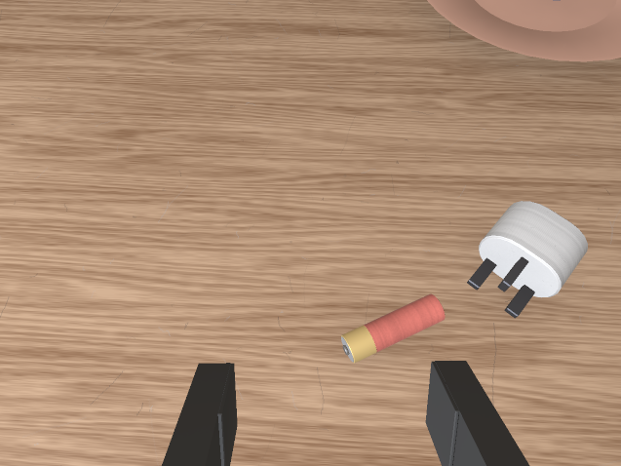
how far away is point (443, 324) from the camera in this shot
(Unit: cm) 23.5 cm.
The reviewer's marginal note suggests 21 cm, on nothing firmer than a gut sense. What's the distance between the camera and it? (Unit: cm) 23.5 cm.
